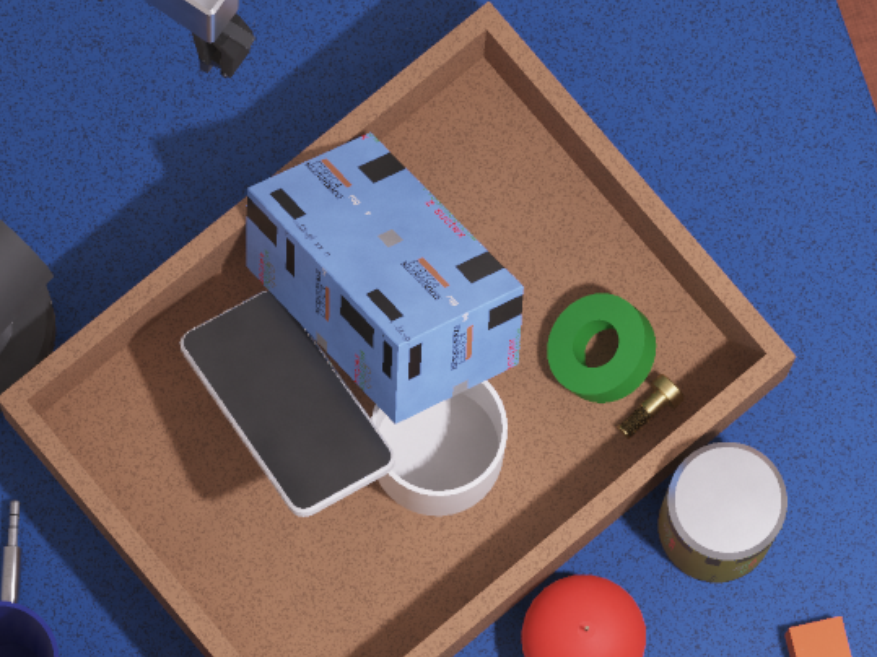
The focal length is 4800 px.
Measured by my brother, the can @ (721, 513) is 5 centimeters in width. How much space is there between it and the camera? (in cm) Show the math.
True span = 5.0 cm (as stated)
Edge pixels: (670, 486), (773, 538)
Apparent span = √((773 − 670)² + (538 − 486)²) = 115 px
Depth = focal length × true span / apparent span = 4800 × 5.0 / 115 = 208.7 cm
